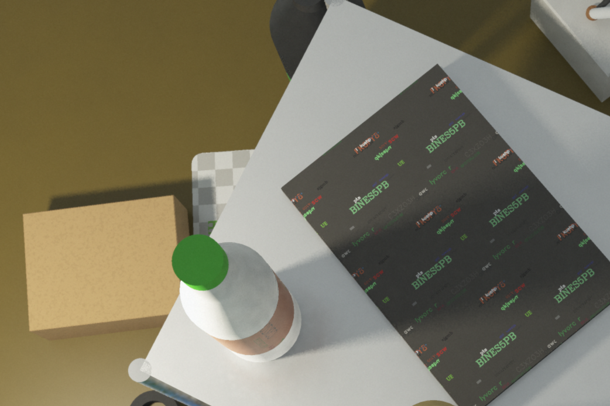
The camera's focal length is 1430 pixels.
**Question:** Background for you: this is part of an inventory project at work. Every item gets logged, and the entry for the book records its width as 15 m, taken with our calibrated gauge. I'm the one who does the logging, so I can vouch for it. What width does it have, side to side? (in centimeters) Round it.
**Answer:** It looks closer to 15 centimeters, so I'd double-check that 15 m.

